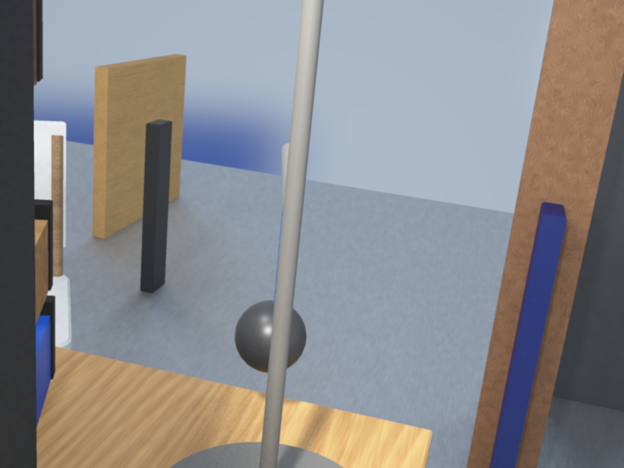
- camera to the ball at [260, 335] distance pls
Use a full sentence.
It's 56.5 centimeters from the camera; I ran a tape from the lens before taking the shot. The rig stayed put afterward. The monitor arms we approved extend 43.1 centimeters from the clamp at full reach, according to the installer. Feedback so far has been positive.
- The camera depth at the ball at [260, 335] is 56.5 centimeters.
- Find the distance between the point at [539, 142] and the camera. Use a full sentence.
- The range from the camera to the point at [539, 142] is 152.3 centimeters.
